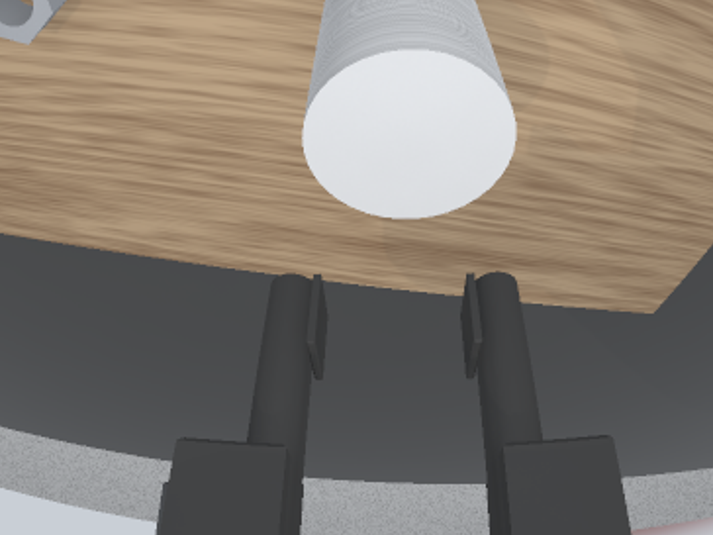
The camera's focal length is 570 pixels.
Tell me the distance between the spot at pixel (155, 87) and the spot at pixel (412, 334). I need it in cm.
20.8 centimeters
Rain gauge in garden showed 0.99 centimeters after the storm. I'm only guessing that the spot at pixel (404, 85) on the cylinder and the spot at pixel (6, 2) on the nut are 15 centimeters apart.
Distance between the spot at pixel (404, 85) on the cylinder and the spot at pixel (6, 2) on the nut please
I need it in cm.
16.2 centimeters
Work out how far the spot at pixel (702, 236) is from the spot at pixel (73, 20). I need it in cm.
31.8 centimeters
